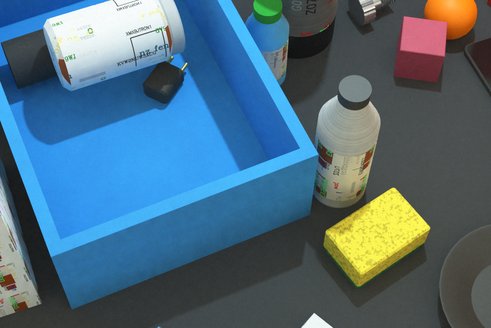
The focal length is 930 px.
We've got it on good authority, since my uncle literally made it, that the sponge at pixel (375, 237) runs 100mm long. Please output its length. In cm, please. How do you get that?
Real size = 10.0 cm (as stated)
No estimate is needed, so the answer is 10.0 cm.
